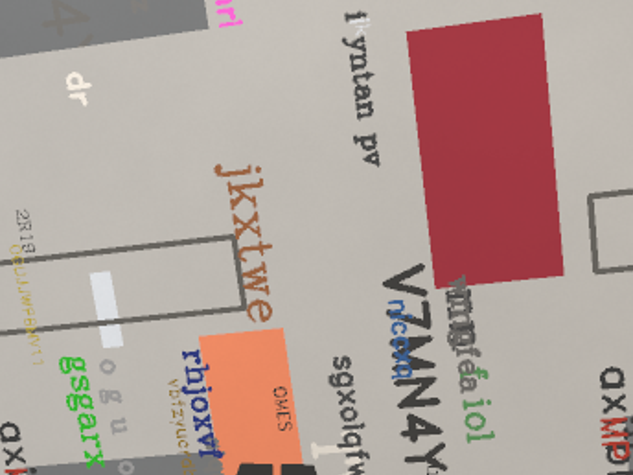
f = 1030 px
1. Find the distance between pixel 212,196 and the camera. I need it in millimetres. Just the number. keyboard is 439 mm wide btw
242
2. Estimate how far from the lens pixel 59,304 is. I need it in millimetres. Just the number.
251
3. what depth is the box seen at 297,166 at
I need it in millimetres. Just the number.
239
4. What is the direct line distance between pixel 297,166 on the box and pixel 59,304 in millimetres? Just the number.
68
